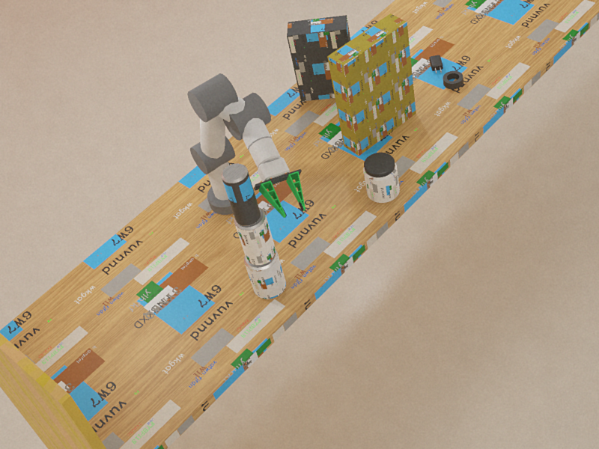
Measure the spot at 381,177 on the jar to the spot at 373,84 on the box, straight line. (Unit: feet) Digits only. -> 0.8
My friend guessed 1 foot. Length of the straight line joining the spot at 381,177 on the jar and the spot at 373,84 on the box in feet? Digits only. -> 0.8
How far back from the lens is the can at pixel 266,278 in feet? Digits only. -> 6.4
